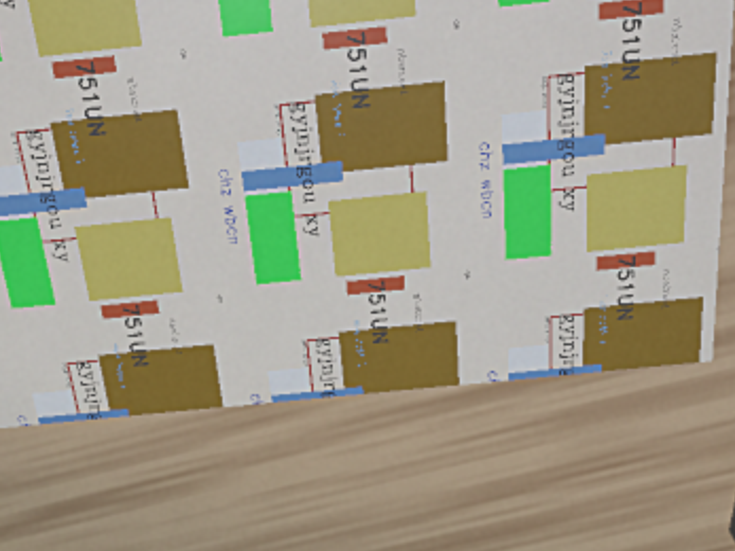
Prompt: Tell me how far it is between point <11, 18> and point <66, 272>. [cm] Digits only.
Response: 7.2

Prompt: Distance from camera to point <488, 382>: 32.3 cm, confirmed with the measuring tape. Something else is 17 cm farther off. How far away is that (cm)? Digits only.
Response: 49.3

